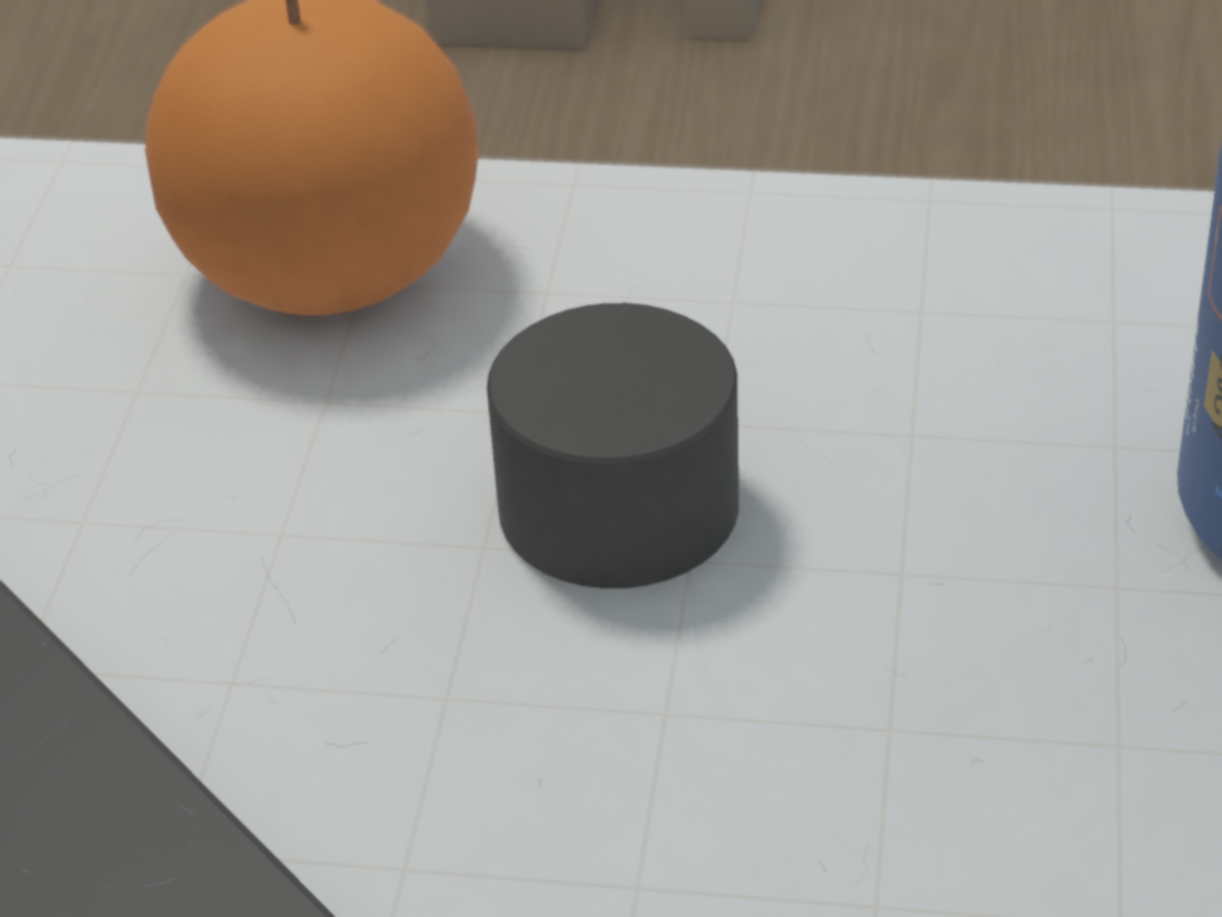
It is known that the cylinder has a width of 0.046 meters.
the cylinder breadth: 0.046 meters.
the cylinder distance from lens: 0.482 meters.
